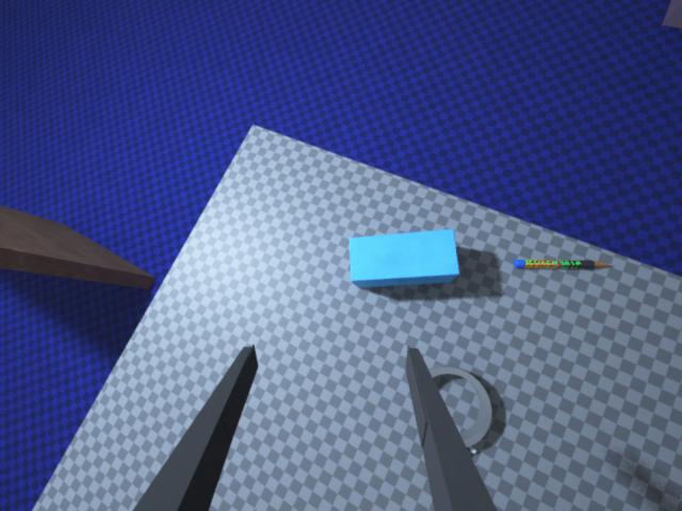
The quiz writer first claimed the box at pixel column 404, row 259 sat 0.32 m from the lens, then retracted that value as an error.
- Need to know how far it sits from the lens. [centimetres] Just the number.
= 36.4
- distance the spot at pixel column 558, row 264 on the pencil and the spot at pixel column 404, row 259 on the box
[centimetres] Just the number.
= 21
